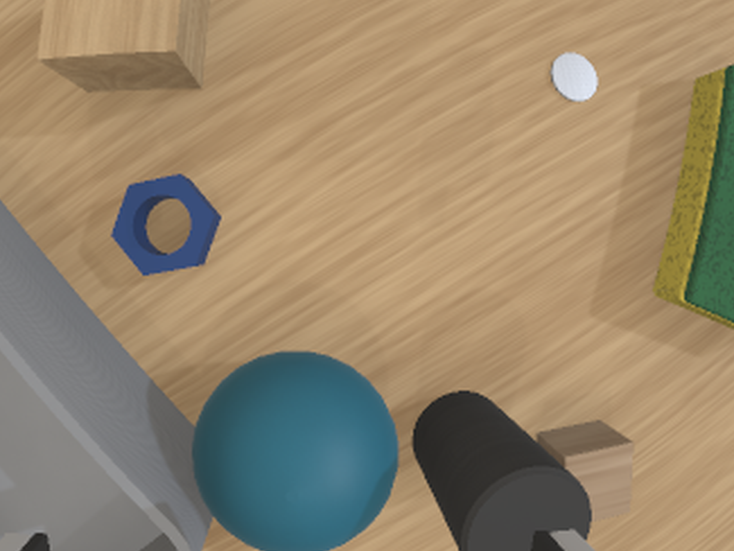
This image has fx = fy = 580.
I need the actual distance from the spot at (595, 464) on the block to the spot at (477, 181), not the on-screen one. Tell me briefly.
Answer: roughly 0.112 m
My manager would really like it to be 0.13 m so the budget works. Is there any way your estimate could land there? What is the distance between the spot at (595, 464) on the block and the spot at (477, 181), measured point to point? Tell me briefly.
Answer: Around 0.112 m, point to point.
